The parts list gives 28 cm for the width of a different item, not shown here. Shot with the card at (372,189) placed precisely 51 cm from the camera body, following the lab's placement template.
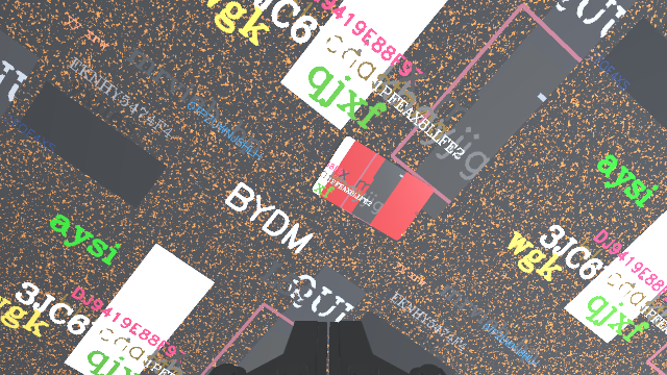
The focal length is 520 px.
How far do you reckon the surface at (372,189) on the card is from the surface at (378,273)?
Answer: 9.2 cm
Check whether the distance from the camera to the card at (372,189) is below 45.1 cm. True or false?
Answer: False
